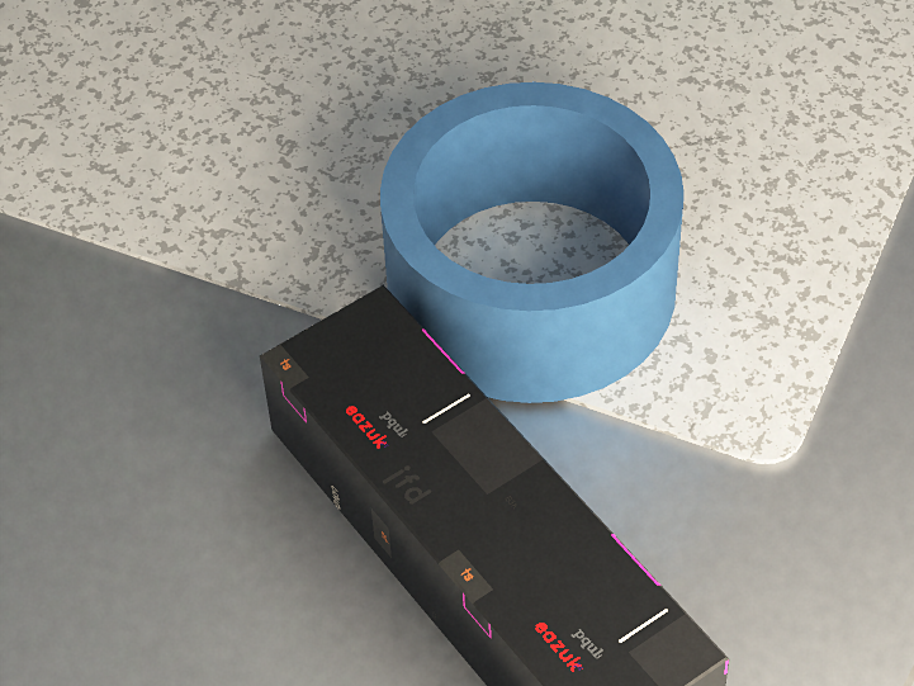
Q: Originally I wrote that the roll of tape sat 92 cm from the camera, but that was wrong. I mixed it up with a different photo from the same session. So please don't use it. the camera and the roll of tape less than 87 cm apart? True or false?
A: True.
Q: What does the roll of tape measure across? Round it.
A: About 9 cm.
